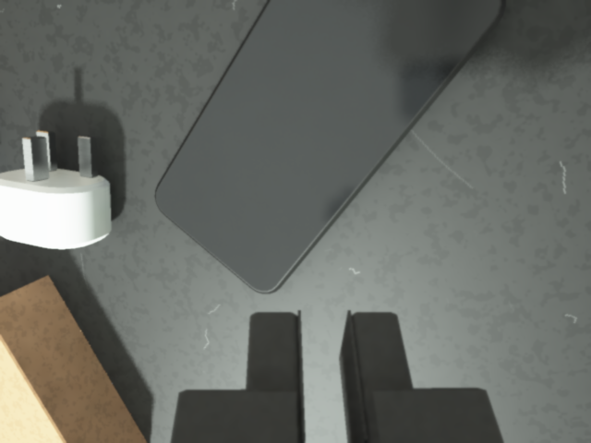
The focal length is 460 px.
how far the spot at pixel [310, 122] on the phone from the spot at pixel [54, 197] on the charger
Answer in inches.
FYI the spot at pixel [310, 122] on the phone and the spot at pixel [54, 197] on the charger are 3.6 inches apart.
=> 3.6 inches.
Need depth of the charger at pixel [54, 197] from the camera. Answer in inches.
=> 6.2 inches.
